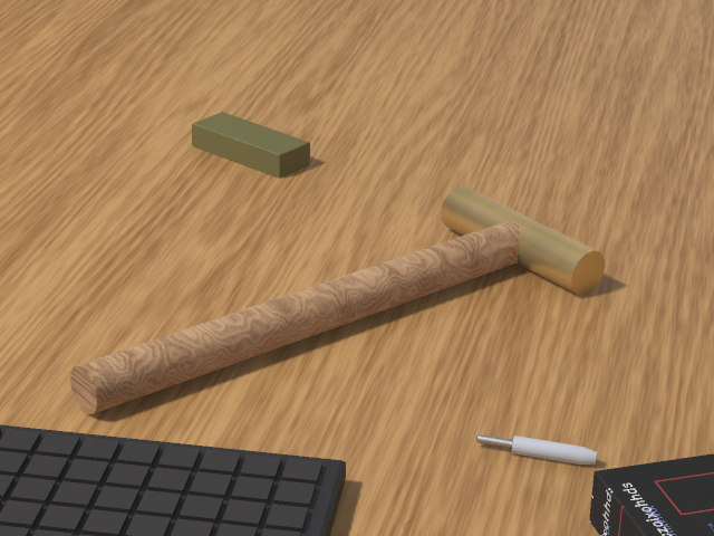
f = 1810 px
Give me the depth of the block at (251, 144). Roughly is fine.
The depth is 1.16 meters.
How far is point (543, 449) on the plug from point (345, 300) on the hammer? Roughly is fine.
~0.16 meters
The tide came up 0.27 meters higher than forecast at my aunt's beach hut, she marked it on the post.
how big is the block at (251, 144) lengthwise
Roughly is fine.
About 0.08 meters.
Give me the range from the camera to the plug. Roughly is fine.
It's 0.86 meters away.
